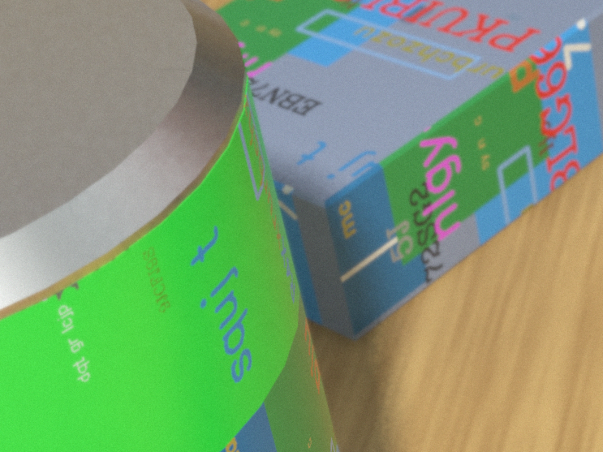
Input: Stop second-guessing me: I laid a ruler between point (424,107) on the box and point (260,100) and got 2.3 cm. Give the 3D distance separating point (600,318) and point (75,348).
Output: Approximately 12 cm
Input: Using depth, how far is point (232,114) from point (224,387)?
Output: Approximately 1.9 cm
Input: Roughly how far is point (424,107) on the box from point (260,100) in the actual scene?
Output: 2.3 cm
